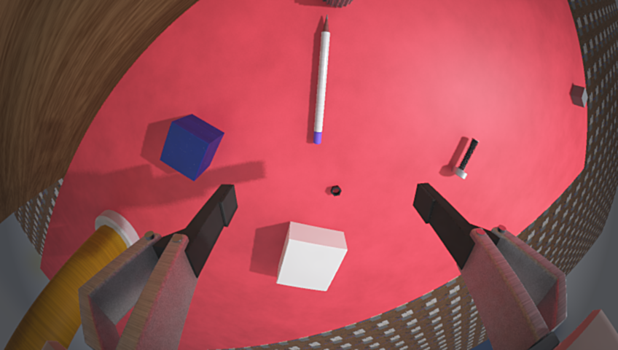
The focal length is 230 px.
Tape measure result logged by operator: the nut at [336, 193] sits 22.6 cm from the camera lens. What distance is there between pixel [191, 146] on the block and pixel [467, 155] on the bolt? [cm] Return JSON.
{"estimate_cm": 26.9}
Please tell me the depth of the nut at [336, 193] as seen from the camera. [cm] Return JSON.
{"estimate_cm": 22.6}
